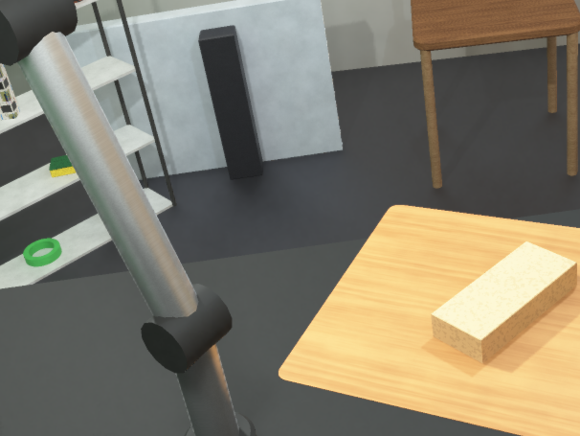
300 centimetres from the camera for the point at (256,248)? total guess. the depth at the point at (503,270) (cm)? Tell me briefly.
That's 103.7 centimetres.
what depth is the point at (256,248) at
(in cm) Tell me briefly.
It's about 263.7 centimetres away.
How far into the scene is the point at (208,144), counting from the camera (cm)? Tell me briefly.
About 299.5 centimetres.
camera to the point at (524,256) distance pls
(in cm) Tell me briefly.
Roughly 105.2 centimetres.
